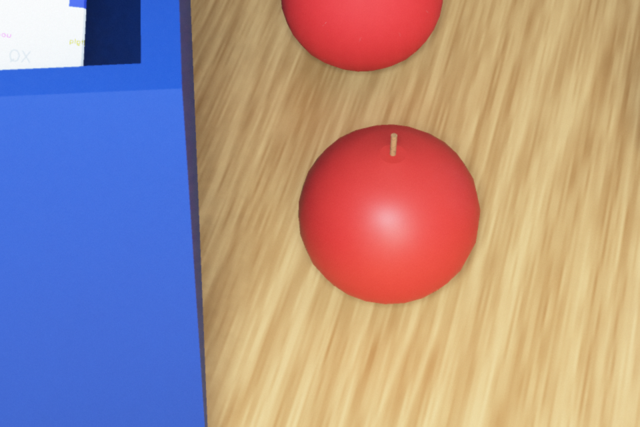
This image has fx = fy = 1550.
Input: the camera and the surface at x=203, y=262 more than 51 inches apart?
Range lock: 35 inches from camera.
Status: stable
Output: Nope
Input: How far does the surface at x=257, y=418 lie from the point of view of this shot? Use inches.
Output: Approximately 32.1 inches
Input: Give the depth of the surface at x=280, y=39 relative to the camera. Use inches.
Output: Approximately 40.4 inches
